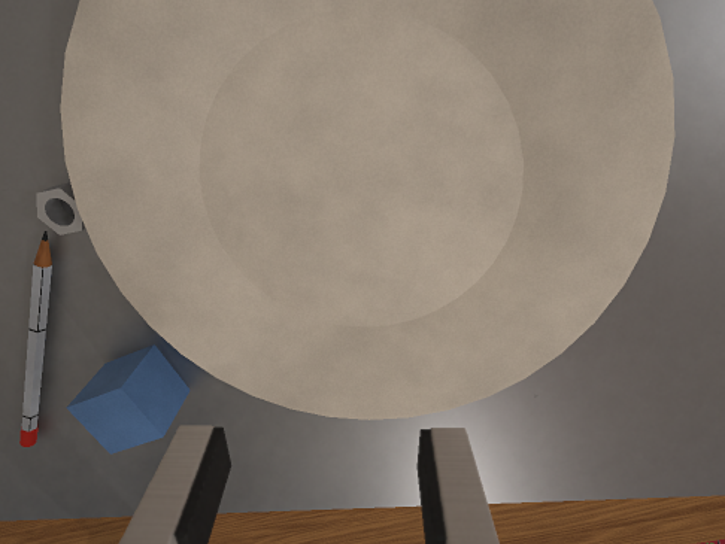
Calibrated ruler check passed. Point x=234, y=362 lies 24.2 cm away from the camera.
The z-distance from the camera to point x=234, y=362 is 24.2 cm.
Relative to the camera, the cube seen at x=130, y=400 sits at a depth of 22.9 cm.
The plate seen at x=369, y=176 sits 20.2 cm from the camera.
